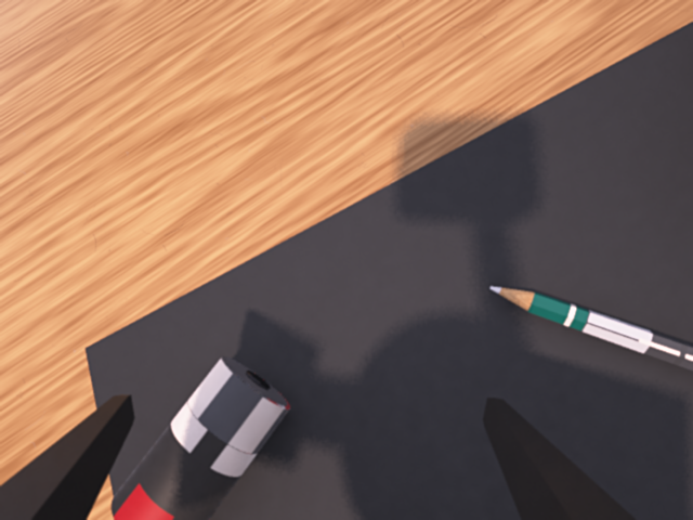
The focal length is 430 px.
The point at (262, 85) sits 249 millimeters from the camera.
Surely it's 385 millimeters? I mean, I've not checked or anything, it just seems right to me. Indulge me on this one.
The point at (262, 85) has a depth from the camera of 249 millimeters.
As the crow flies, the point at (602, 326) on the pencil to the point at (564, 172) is 71 millimeters.
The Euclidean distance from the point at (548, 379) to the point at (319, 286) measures 99 millimeters.
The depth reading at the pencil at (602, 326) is 156 millimeters.
